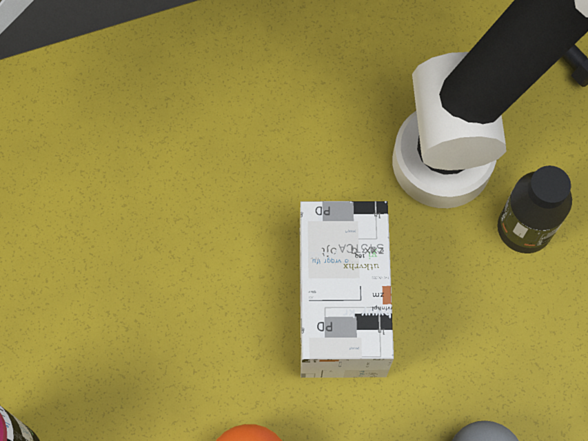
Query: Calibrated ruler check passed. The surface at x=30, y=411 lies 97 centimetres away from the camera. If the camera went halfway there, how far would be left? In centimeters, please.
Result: 48.5
